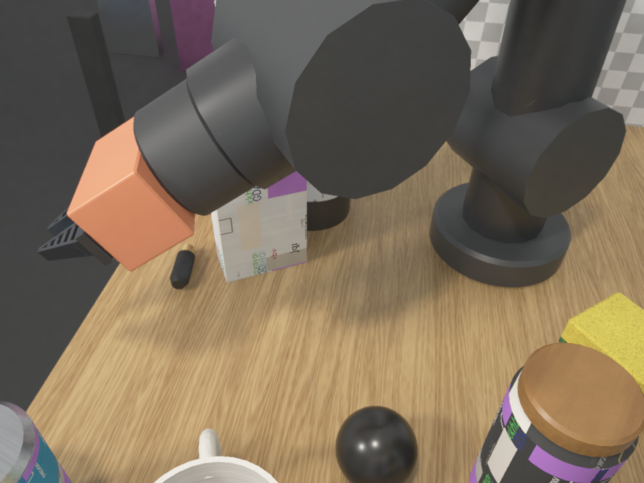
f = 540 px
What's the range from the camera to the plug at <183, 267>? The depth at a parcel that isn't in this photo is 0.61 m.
about 0.51 m
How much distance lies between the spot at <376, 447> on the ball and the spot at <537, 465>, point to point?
about 0.1 m
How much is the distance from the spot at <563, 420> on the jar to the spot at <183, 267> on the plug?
about 0.36 m
